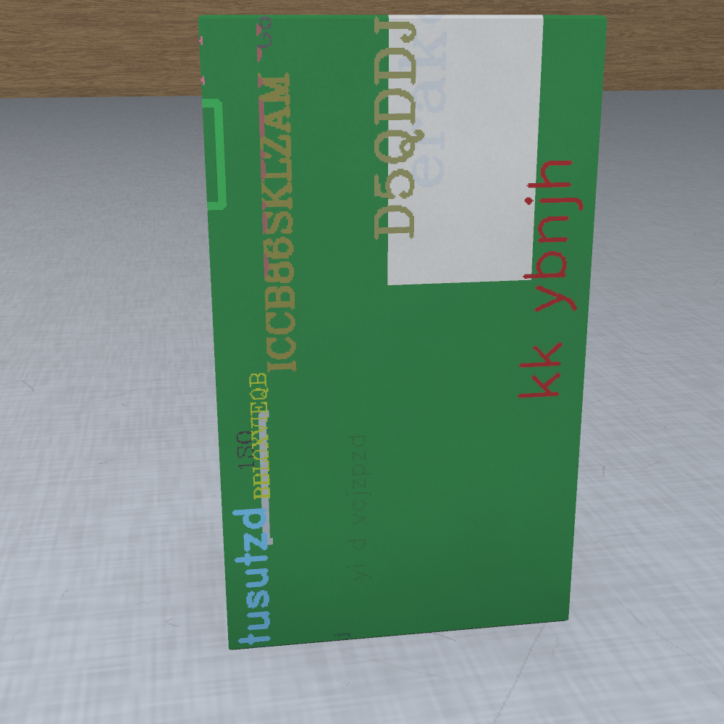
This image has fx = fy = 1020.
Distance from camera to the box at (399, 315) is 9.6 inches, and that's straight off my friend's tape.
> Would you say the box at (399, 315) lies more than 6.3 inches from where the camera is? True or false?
true
